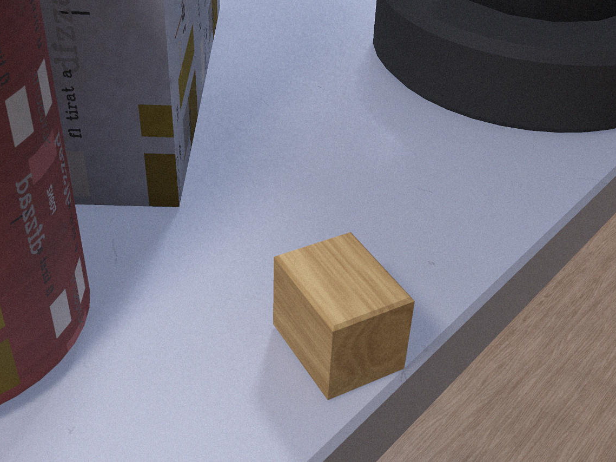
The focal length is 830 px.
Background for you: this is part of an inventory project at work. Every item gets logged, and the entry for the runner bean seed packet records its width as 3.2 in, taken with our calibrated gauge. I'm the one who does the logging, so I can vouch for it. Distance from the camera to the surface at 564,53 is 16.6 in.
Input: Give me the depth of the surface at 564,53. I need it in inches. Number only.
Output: 16.6
